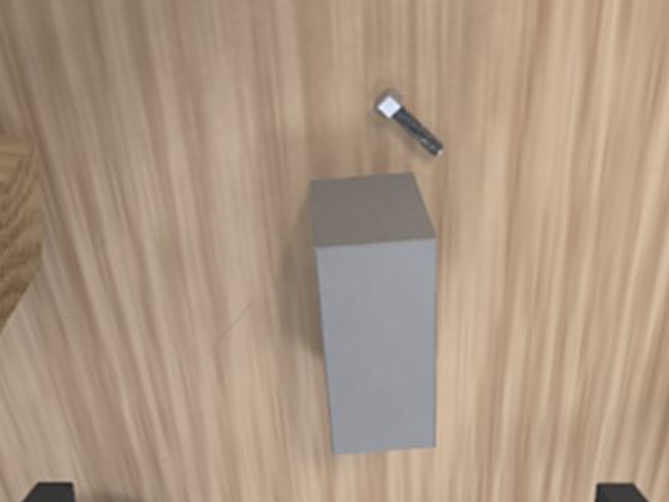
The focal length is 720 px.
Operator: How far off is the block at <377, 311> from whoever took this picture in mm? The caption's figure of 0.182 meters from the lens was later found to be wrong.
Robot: 162 mm
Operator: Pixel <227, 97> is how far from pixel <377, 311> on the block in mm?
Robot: 63 mm
